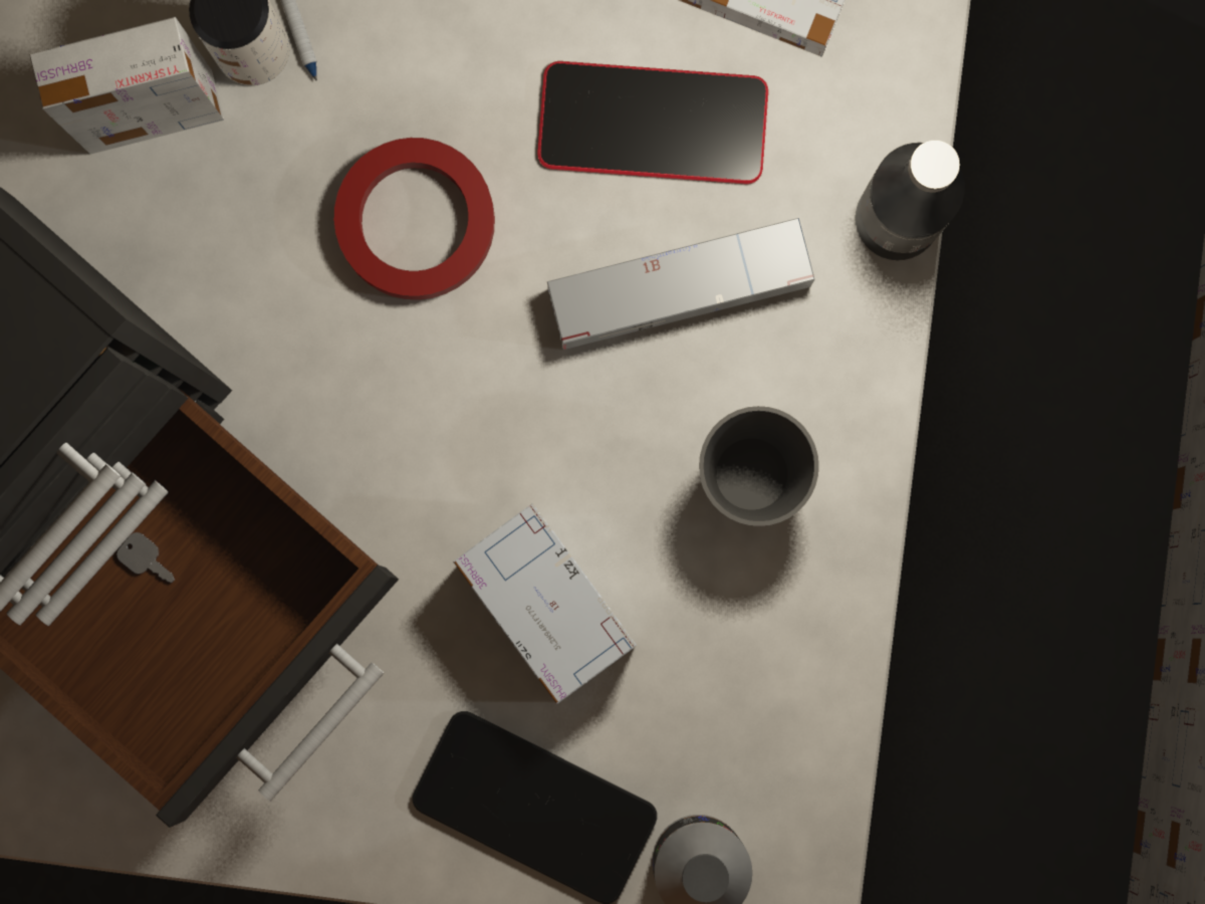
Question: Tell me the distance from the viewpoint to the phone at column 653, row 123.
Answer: 2.03 m

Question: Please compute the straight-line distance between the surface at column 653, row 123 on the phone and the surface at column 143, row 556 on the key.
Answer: 0.47 m

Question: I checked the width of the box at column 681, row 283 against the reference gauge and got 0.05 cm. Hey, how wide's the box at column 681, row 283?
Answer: It looks closer to 0.05 m, so I'd double-check that 0.05 cm.

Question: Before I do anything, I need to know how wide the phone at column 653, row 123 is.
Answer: 0.08 m

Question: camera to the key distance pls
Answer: 1.91 m

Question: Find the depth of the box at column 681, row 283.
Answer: 1.99 m

